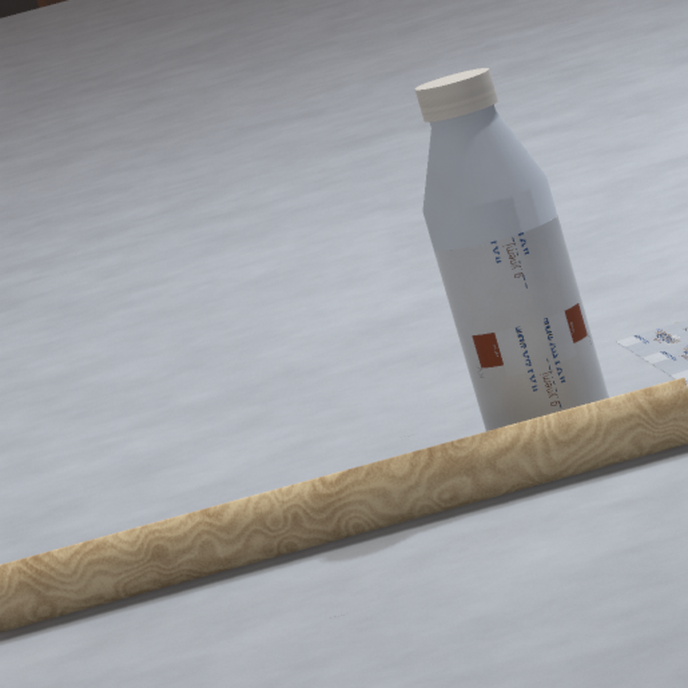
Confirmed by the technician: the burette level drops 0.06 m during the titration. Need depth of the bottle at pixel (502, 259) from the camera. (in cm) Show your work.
Actual size ≈ 13.7 cm
Edges: (451, 74), (546, 414)
Apparent size = √((546 - 451)² + (414 - 74)²) = 353 px
Focal length ≈ 4110 px
Distance = focal length · actual size / apparent size = 4110 · 13.7 / 353 = 159.5 cm
